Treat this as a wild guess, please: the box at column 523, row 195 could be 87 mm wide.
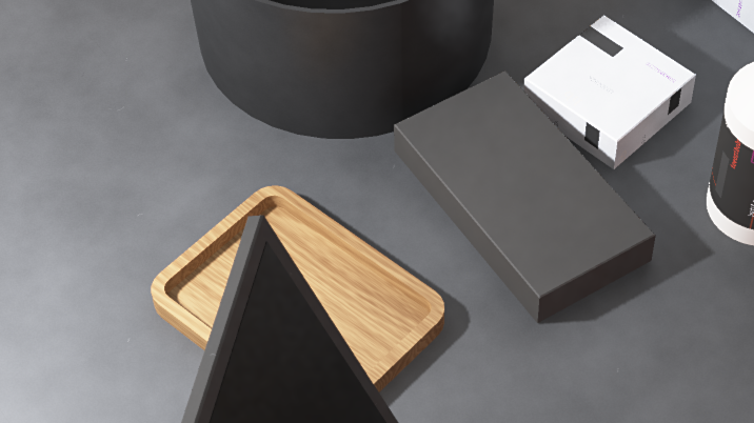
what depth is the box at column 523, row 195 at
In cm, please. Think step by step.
Actual size ≈ 8.7 cm
Edges: (467, 238), (575, 148)
Size in the image = √((575 − 467)² + (238 − 148)²) = 141 px
Focal length ≈ 1730 px
Depth = focal length × actual size ÷ size in the image = 1730 × 8.7 ÷ 141 = 106.7 cm
